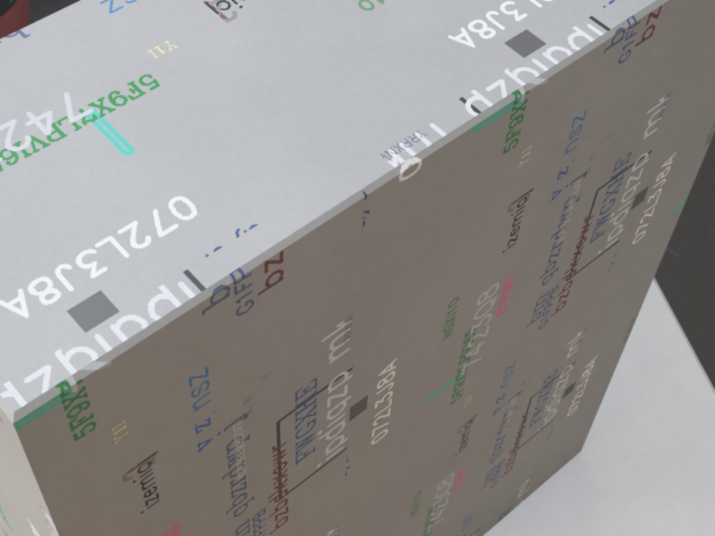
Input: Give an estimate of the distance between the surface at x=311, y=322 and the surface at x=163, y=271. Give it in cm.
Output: Roughly 3.1 cm
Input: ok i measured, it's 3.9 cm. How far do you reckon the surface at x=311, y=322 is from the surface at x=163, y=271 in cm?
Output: 3.9 cm
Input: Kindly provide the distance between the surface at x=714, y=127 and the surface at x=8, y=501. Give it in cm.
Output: Roughly 20.2 cm
